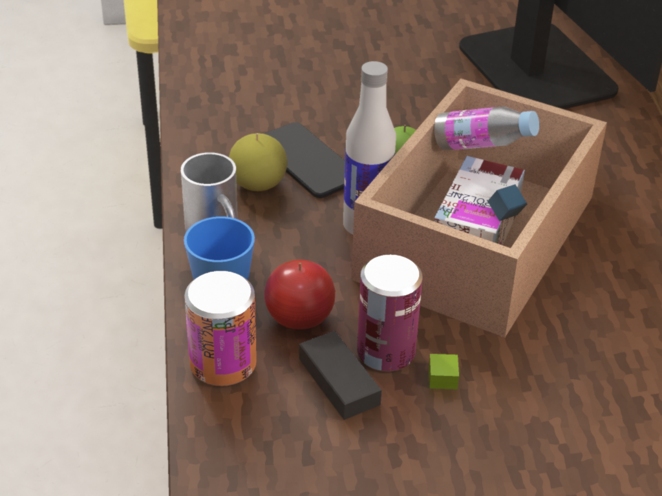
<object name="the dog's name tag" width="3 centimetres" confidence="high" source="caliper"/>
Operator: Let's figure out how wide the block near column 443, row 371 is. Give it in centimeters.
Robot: 3 centimetres
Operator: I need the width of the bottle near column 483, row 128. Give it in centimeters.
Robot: 5 centimetres
